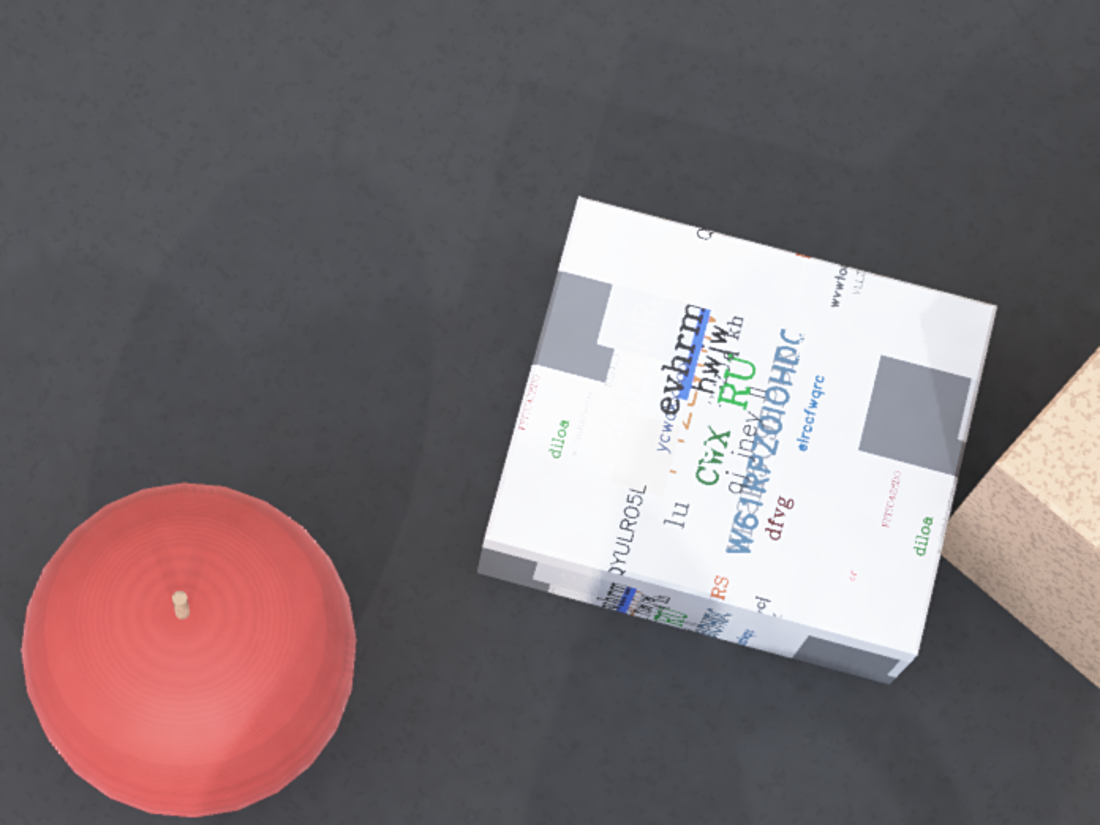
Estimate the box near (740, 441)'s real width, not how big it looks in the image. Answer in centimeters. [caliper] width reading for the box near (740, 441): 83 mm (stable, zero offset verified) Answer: 8.3 cm
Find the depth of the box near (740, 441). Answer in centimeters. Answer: 50.9 cm
